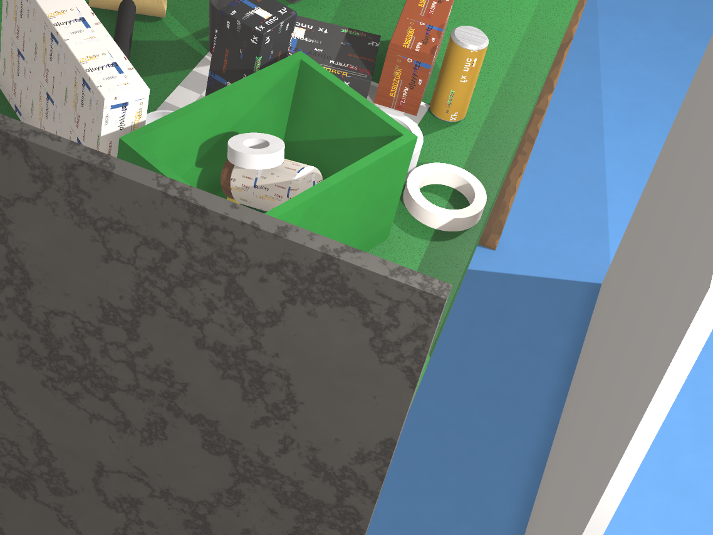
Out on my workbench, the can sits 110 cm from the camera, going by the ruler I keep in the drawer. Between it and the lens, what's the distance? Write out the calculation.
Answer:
Depth = 110.0 cm (from the question)
So the depth is 110.0 cm.
